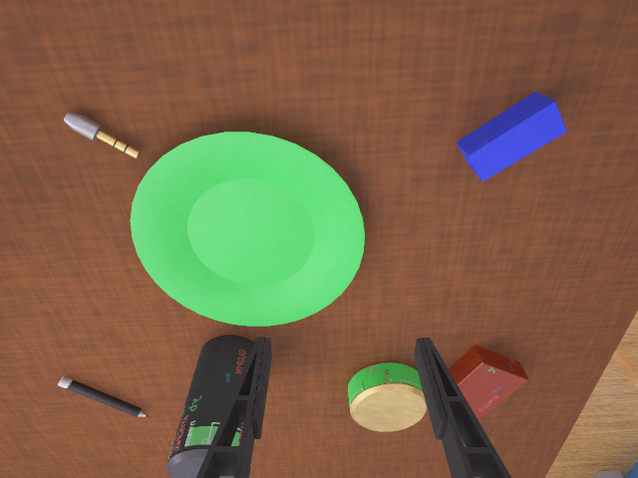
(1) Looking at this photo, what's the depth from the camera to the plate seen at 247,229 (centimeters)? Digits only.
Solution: 32
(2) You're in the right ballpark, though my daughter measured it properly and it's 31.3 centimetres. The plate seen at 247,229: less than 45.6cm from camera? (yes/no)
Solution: yes
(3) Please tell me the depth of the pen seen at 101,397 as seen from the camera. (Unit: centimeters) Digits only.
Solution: 42.4
